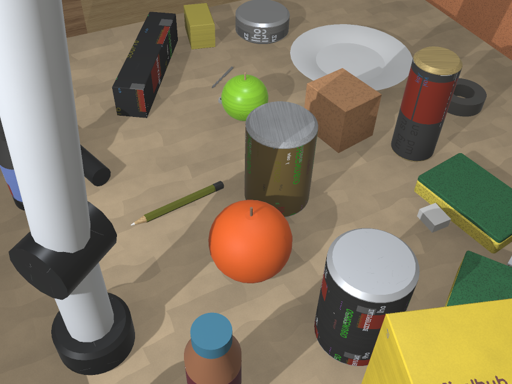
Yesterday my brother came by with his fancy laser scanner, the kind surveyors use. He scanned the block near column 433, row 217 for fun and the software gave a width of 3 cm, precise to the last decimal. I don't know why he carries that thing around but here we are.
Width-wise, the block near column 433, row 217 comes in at 3 cm.
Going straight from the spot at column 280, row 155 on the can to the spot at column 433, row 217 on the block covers 19.5 cm.
